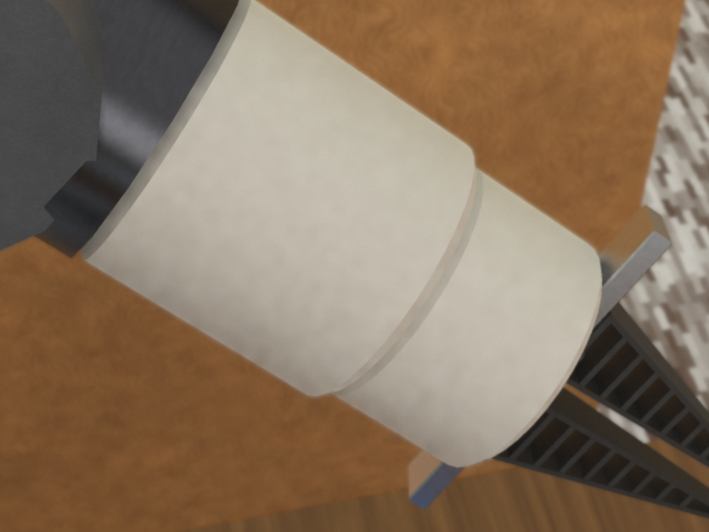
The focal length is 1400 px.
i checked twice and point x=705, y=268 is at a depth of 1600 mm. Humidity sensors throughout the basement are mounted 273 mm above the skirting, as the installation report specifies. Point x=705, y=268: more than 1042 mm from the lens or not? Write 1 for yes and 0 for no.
1

